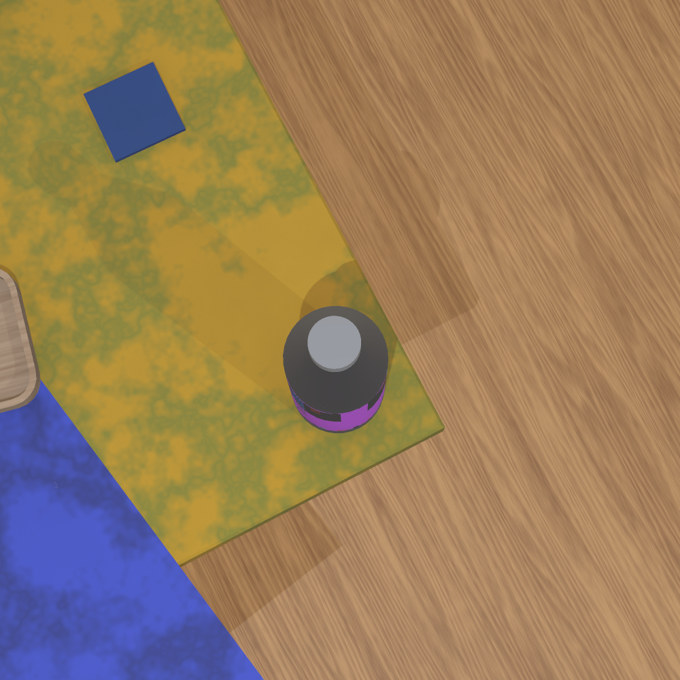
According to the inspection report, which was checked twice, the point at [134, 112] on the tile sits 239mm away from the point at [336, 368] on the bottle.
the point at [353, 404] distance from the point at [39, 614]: 212mm
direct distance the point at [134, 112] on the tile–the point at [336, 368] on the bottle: 239mm
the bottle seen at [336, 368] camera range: 693mm
